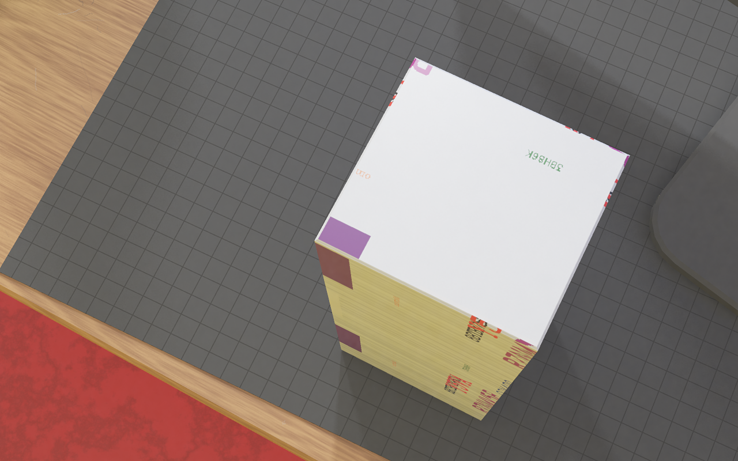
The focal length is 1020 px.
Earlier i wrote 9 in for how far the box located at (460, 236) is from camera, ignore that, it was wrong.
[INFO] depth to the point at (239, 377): 19 in.
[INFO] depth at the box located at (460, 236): 12 in.
